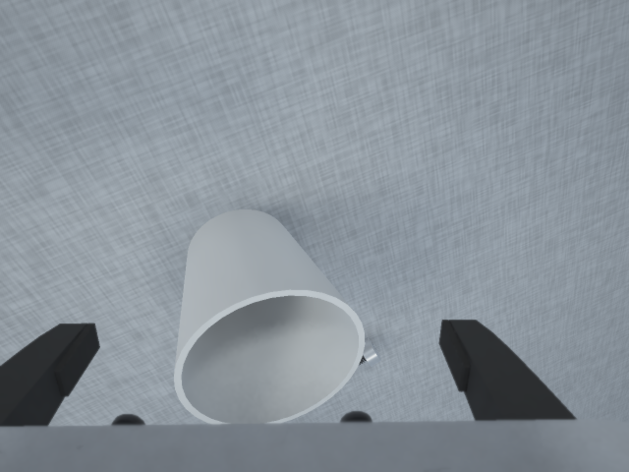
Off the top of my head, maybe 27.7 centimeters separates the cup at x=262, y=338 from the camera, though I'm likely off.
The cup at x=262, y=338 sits 27 centimeters from the camera.
